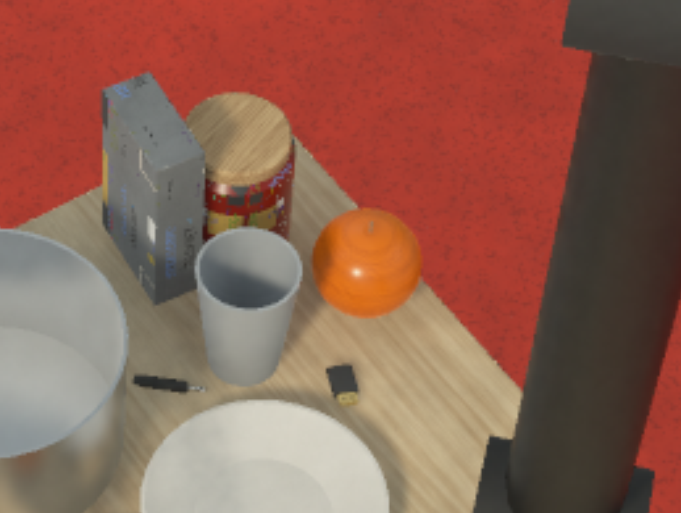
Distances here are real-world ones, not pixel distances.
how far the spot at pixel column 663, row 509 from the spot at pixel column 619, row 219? Approximately 157 cm.
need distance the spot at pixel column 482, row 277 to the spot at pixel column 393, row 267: Approximately 123 cm.
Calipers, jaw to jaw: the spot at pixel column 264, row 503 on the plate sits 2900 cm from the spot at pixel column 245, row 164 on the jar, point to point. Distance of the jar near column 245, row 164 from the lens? Approximately 195 cm.
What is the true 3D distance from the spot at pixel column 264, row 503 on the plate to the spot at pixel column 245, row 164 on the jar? Roughly 25 cm. The 2900 cm figure must have the wrong number or unit.
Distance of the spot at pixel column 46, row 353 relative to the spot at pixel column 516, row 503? Approximately 42 cm.
